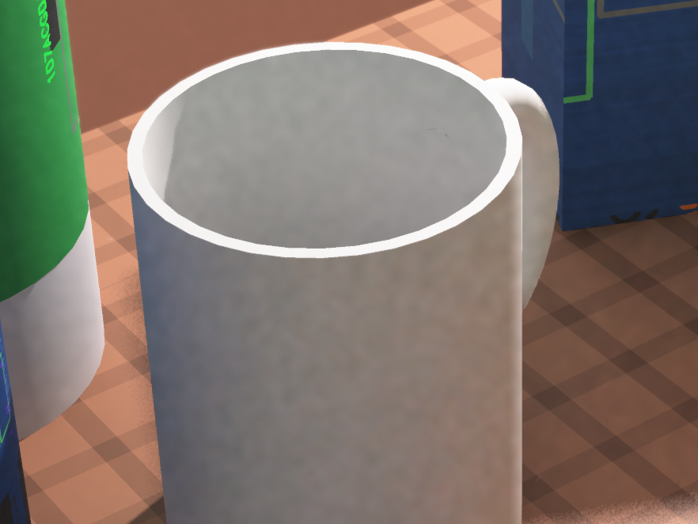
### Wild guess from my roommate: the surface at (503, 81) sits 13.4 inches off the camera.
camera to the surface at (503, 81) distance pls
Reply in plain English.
The range from the camera to the surface at (503, 81) is 21.3 inches.

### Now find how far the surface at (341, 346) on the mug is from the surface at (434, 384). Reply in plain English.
A straight line from the surface at (341, 346) on the mug to the surface at (434, 384) would be 0.9 inches long.

